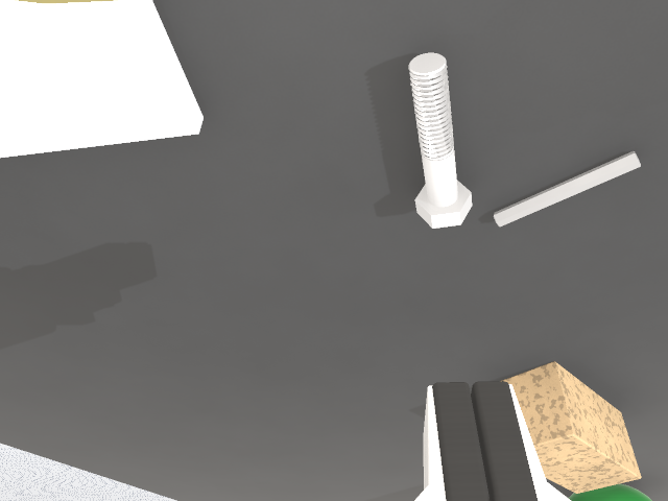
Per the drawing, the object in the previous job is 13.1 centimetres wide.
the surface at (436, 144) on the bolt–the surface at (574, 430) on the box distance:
19.9 centimetres
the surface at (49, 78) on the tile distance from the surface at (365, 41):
9.9 centimetres
